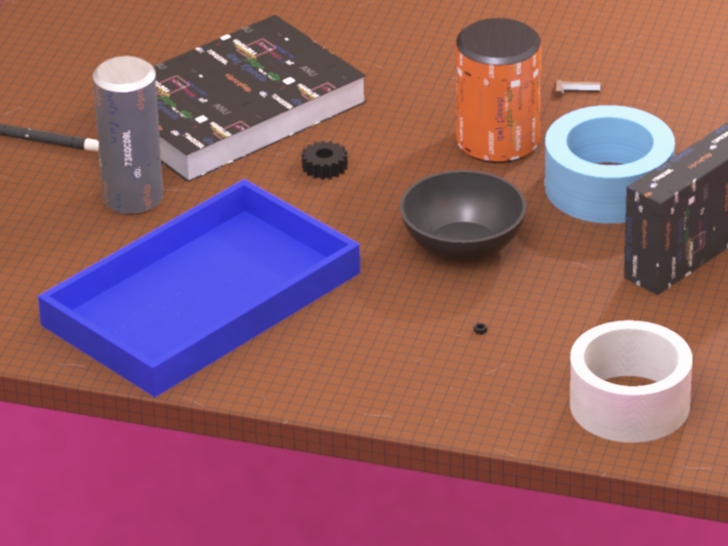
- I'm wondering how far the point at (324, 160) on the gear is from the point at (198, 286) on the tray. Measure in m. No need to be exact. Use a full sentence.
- The vector from the point at (198, 286) on the tray to the point at (324, 160) on the gear has a length of 0.2 m.
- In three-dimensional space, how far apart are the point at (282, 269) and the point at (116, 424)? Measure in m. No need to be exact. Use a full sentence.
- The distance from the point at (282, 269) to the point at (116, 424) is 0.9 m.
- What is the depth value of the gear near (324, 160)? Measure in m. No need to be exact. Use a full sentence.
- The camera depth at the gear near (324, 160) is 3 m.
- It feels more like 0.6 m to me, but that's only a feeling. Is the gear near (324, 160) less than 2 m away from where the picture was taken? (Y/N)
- N
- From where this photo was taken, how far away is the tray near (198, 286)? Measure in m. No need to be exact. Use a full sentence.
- Measured from the camera, the tray near (198, 286) is 2.9 m away.
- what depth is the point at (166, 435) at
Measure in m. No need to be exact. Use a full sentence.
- The distance from the camera to the point at (166, 435) is 3.7 m.
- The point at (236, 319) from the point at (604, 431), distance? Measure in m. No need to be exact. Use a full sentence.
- A string stretched from the point at (236, 319) to the point at (604, 431) would measure 0.3 m.
